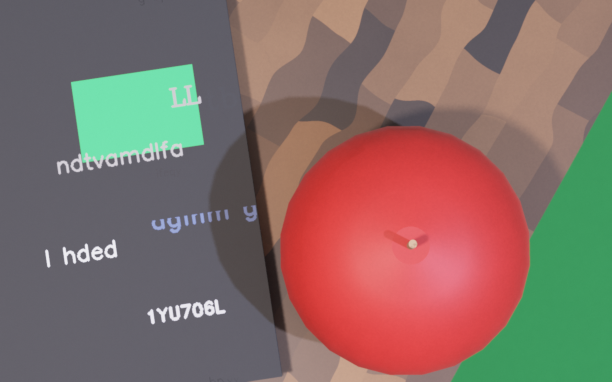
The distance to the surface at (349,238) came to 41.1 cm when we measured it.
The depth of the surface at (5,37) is 45.9 cm.
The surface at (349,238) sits 41.1 cm from the camera.
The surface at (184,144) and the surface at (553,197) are 69.8 cm apart.
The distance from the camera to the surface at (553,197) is 113 cm.
